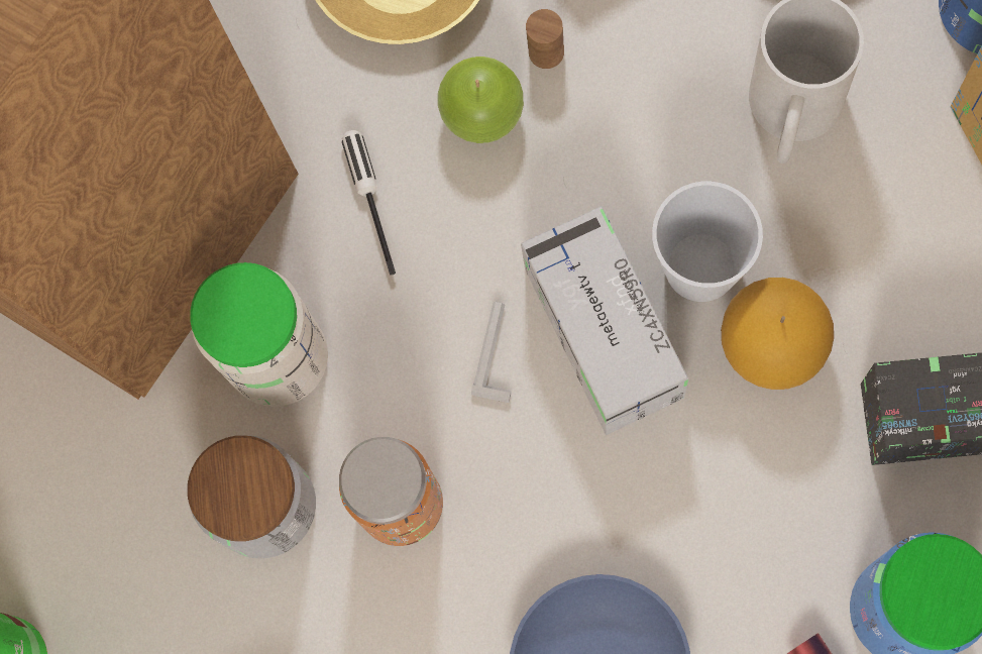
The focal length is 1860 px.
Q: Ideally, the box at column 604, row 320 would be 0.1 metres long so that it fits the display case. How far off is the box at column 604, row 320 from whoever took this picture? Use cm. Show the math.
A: Real span ~ 14.8 cm
Edges: (559, 226), (650, 413)
Span in the image = sqrt((650 - 559)**2 + (413 - 226)**2) = 208 px
Distance from the camera = focal length * real span / span in the image = 1860 * 14.8 / 208 = 132.3 cm
